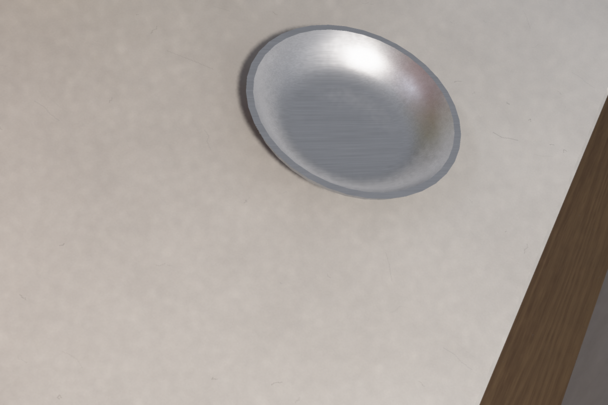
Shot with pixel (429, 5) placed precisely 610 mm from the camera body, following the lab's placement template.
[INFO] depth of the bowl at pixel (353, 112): 527 mm
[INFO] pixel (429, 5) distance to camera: 610 mm
